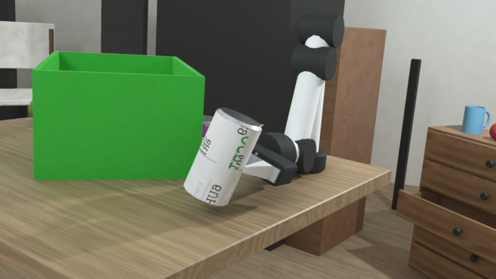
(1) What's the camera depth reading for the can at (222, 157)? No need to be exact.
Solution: 70 centimetres
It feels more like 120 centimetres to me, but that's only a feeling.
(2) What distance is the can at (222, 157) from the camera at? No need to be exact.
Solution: 70 centimetres
